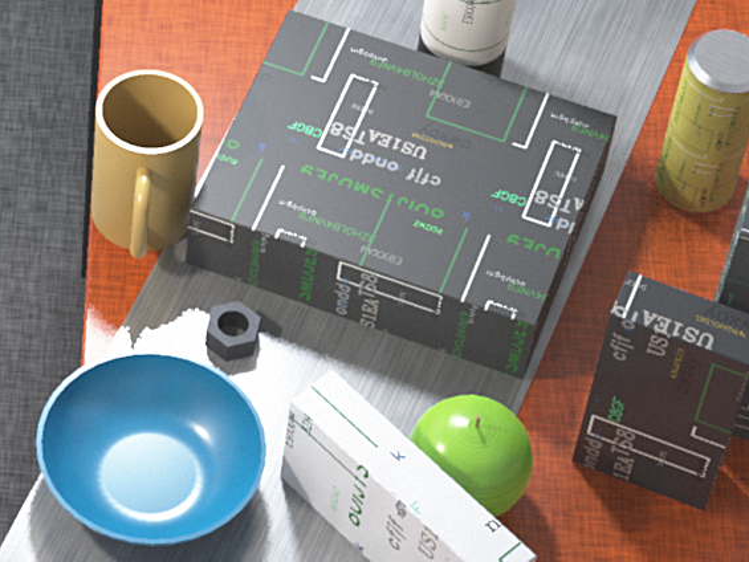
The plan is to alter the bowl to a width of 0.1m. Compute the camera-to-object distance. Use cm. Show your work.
Real size: about 14.0 cm
Edge pixels: (37, 448), (265, 448)
Size in the image = 265 - 37 = 228 px
Focal length: about 3210 px
Depth = focal length * real size / size in the image = 3210 * 14.0 / 228 = 197.1 cm
